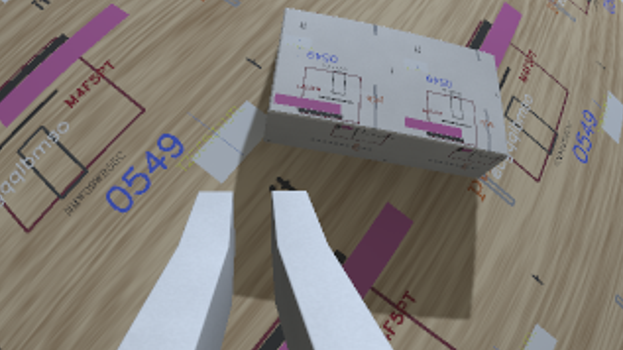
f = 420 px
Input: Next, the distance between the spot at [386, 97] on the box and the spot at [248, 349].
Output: 11.9cm
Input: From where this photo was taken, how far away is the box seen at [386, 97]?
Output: 17.7cm
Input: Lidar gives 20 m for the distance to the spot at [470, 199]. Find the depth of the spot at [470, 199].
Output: 20 m can't be right. It looks like about 20.2cm.
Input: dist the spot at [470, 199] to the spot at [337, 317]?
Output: 14.8cm
